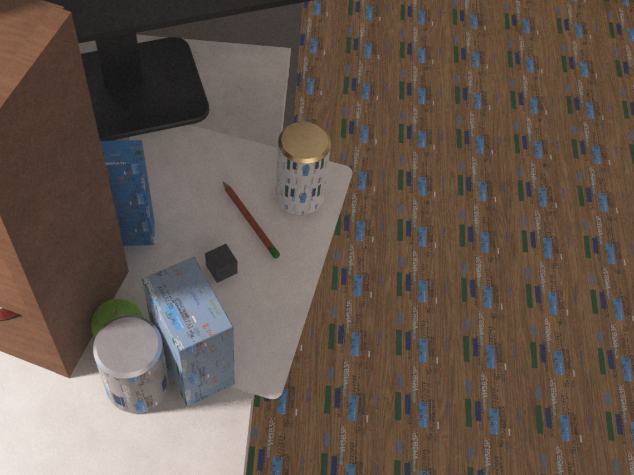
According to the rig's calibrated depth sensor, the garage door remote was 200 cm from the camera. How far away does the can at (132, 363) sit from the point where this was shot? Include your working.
Real size ~ 7.0 cm
Opposite edges: (99, 372), (164, 356)
Size in the image = sqrt((164 - 99)**2 + (372 - 356)**2) = 67 px
Focal length ~ 870 px
Depth = focal length * real size / size in the image = 870 * 7.0 / 67 = 90.9 cm
